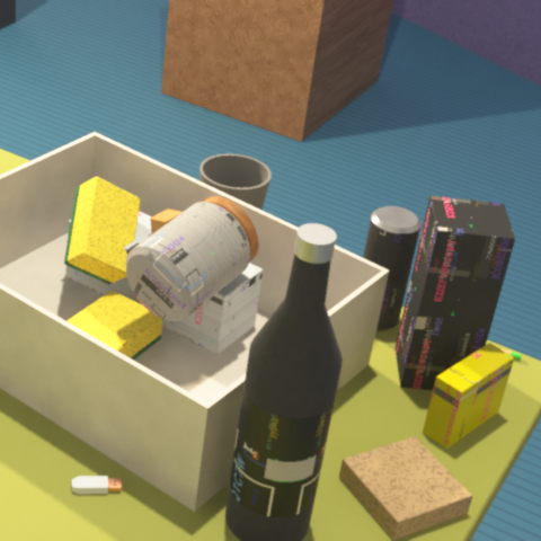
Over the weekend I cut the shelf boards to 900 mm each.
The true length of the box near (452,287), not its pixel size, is 204 mm.
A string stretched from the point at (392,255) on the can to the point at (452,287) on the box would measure 107 mm.
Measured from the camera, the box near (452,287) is 1201 mm away.
